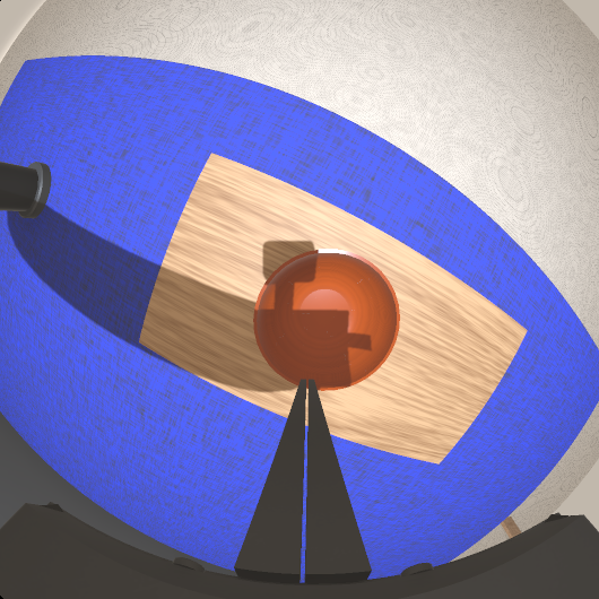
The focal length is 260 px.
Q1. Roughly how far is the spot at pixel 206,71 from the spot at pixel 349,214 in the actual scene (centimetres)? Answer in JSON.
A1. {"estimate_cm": 25.1}

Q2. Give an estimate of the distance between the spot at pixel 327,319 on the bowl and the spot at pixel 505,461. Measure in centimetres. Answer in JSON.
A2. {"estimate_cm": 44.9}

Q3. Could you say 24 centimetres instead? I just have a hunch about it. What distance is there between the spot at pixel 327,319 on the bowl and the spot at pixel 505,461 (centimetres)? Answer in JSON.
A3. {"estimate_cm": 44.9}

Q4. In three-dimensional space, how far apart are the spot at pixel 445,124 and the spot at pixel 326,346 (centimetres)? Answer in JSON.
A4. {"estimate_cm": 120.2}

